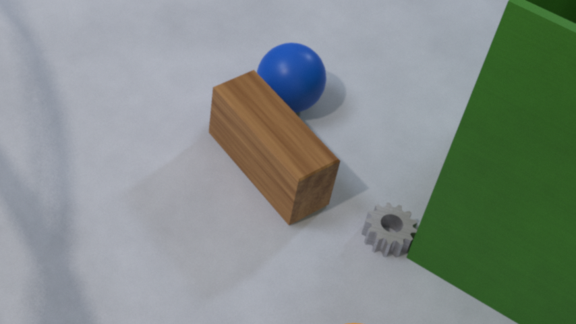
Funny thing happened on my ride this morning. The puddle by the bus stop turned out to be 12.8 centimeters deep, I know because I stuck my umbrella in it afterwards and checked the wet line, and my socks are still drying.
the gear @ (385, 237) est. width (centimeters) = 2.6
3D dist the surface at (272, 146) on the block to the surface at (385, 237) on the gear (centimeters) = 7.3
